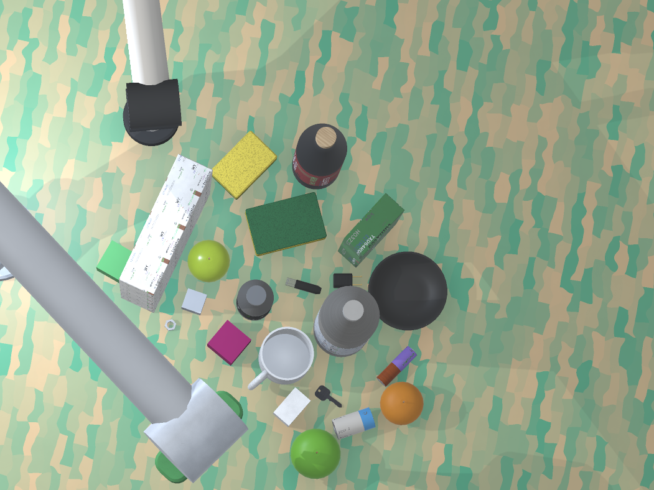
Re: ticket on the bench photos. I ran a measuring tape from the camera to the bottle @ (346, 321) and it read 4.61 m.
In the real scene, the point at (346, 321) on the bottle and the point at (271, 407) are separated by 0.32 m, point to point.
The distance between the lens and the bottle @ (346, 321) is 4.61 m.
